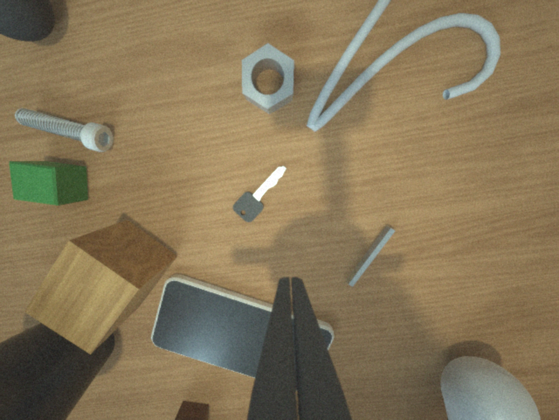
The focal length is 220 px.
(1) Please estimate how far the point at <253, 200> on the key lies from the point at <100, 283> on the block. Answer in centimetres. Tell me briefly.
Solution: About 10.9 centimeters.
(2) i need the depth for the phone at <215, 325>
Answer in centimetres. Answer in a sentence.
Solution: I'd estimate 18.7 centimeters.
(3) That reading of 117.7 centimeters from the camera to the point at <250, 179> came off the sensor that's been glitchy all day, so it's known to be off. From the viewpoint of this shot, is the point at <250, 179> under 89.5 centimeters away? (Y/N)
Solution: Y
